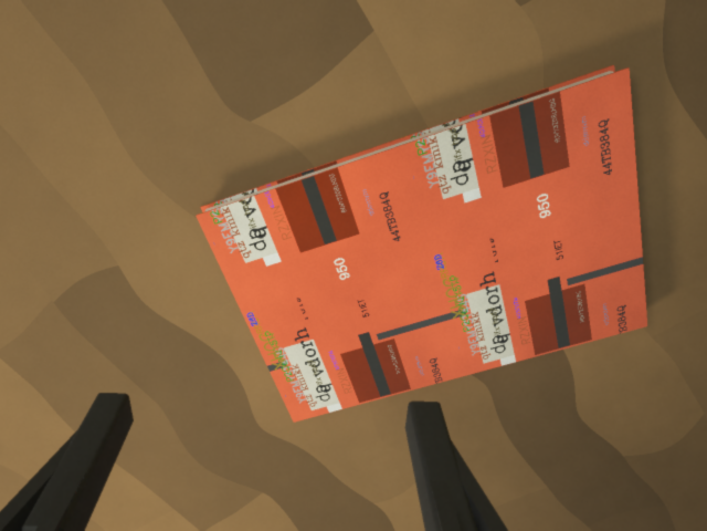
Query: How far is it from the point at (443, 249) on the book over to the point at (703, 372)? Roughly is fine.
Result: I get 17 centimetres.
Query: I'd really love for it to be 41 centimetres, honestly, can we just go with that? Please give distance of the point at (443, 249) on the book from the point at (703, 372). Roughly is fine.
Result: That's roughly 17 centimetres.
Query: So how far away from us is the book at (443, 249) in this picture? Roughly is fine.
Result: That's 23 centimetres.
